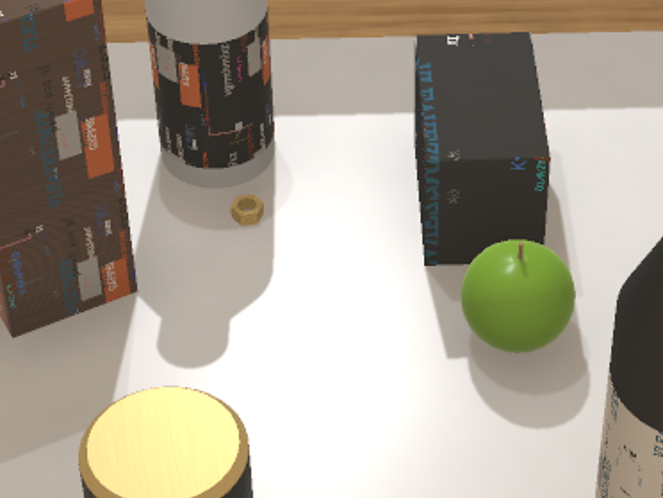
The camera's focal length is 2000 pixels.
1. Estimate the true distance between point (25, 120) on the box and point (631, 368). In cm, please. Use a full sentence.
Taking depth into account, point (25, 120) on the box and point (631, 368) are 33.9 cm apart.
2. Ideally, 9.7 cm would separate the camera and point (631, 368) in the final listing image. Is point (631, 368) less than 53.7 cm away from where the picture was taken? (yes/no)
No.
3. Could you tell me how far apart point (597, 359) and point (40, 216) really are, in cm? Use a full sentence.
From point (597, 359) to point (40, 216) it is 29.9 cm.
